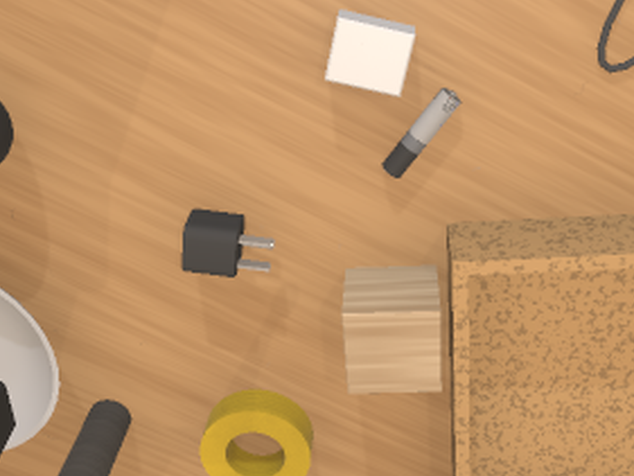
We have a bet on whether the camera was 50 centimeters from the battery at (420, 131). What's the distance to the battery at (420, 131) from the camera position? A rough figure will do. about 37 centimeters
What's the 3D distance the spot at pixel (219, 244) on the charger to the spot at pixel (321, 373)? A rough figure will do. about 10 centimeters
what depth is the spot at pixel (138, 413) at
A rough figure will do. about 47 centimeters
